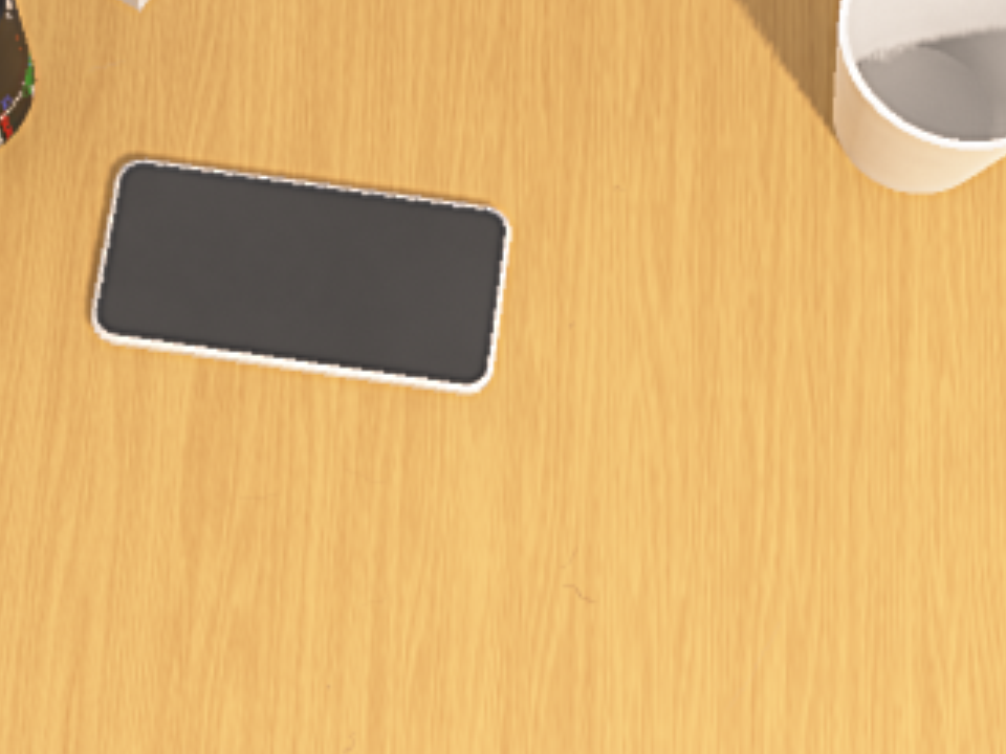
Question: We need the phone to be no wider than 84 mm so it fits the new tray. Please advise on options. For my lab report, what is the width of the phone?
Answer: 74 mm.

